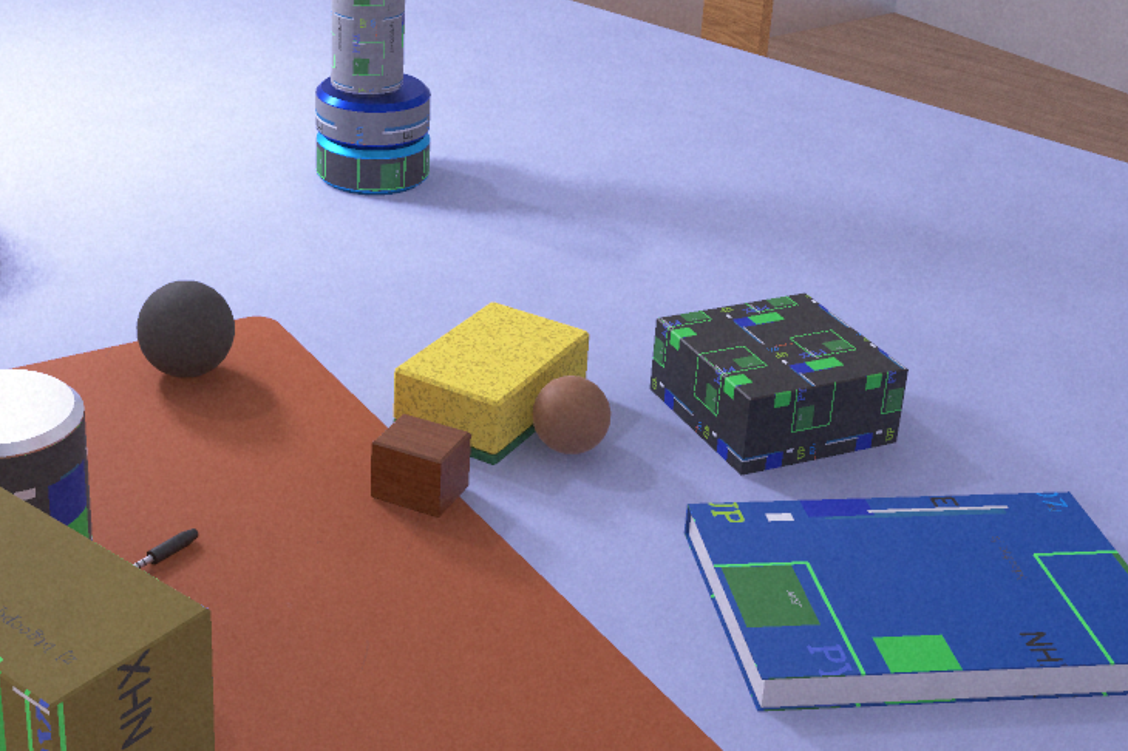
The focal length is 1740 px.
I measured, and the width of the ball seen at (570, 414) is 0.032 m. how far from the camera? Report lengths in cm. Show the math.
Physical size = 3.2 cm (as stated)
Opposite edges: (533, 414), (609, 414)
Apparent size = 609 - 533 = 76 px
Depth = focal length × physical size / apparent size = 1740 × 3.2 / 76 = 73.3 cm
